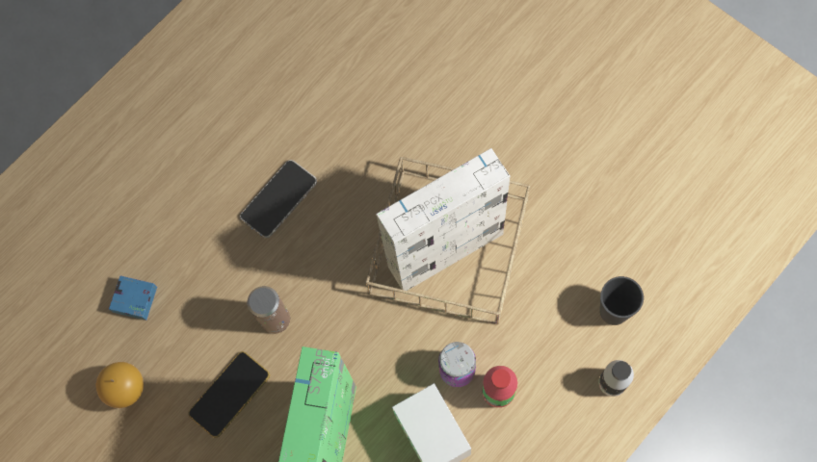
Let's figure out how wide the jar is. 6 cm
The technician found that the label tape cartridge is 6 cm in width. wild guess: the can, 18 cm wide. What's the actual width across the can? 5 cm
